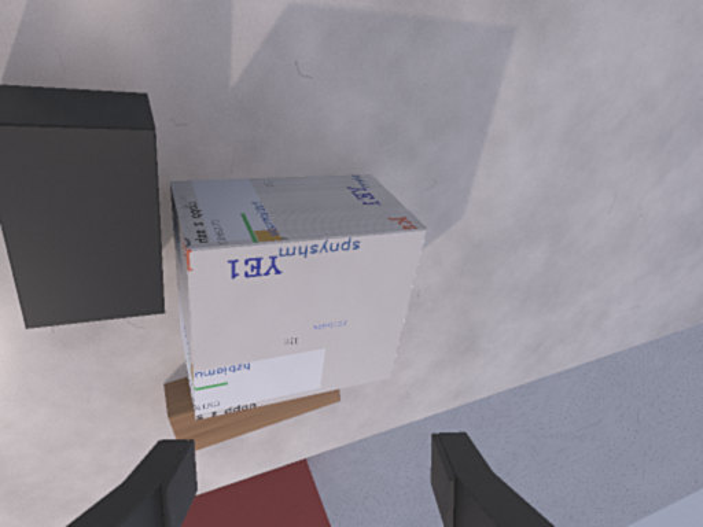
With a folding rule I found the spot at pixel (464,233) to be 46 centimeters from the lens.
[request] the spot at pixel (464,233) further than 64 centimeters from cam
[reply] no
